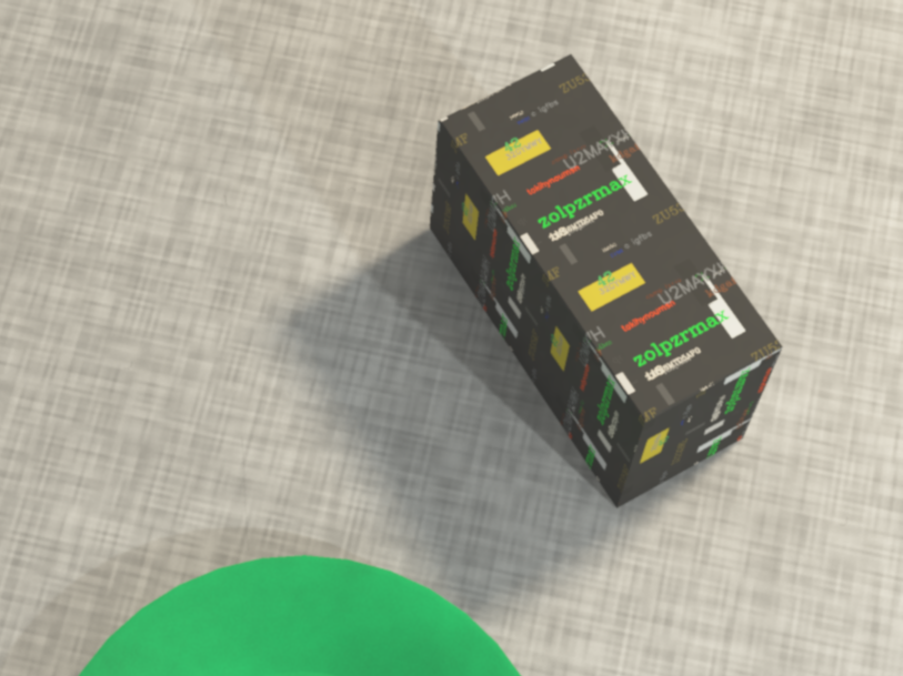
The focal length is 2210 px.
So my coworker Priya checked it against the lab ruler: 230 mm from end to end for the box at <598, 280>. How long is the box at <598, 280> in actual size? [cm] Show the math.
True span ≈ 23.0 cm, as given
There's nothing to calculate: the length is 23.0 cm.
